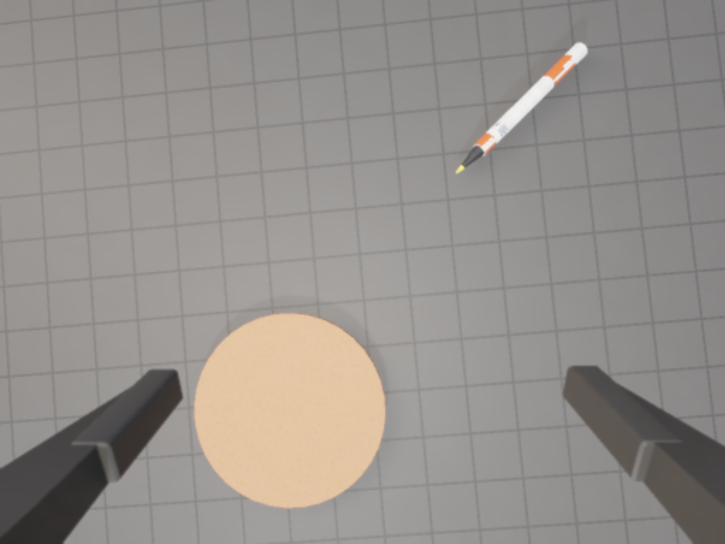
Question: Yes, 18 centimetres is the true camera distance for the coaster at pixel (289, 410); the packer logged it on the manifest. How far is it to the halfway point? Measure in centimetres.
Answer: 9

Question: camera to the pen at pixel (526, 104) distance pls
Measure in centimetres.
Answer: 17.7

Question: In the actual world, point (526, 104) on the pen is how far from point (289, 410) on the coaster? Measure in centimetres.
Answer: 19.9

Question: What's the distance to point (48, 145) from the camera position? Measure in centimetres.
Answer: 19.2

